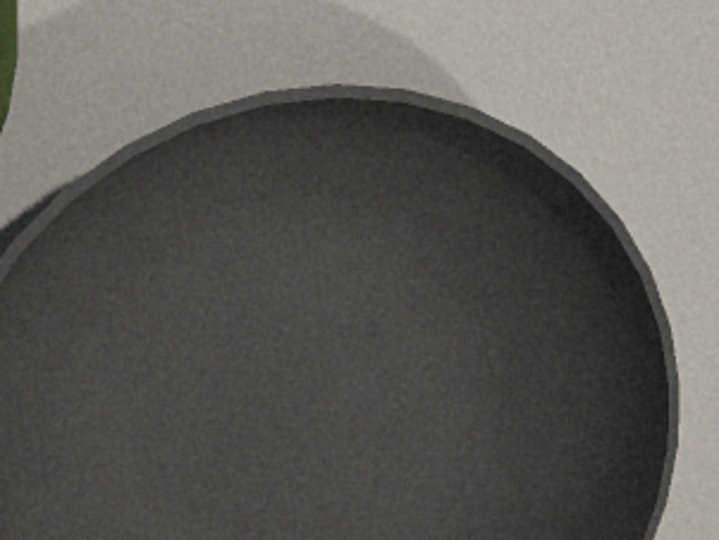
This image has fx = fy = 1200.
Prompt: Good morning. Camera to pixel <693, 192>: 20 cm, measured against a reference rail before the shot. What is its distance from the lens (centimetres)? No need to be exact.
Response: 20 cm

